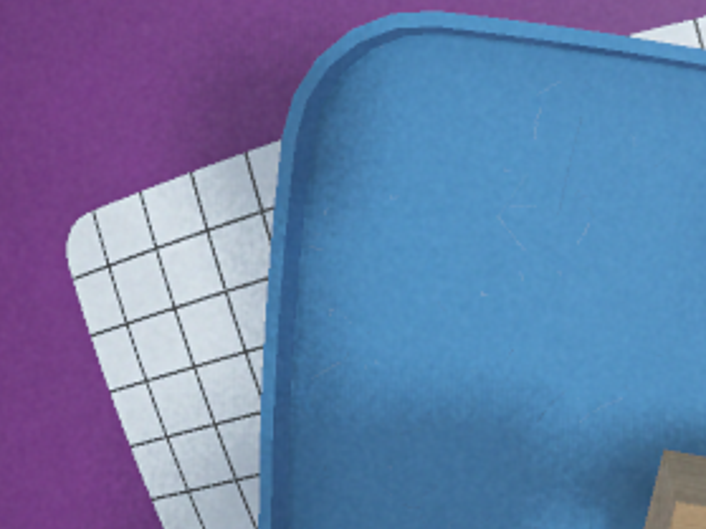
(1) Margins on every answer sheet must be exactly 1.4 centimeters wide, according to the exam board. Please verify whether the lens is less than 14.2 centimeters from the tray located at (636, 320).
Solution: No.
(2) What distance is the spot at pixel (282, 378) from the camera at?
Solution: The depth is 24.4 centimeters.
